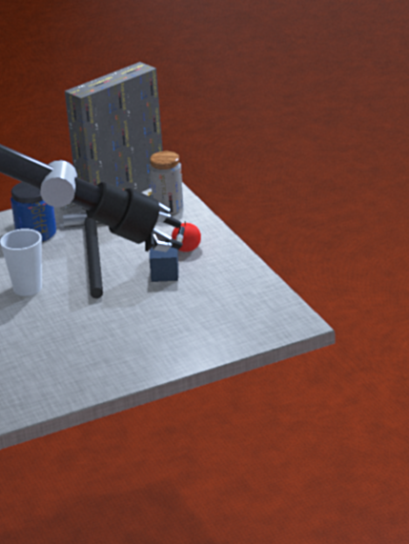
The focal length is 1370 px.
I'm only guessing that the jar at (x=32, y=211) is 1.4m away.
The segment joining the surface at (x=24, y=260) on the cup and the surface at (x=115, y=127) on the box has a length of 0.4m.
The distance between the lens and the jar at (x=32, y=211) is 2.8m.
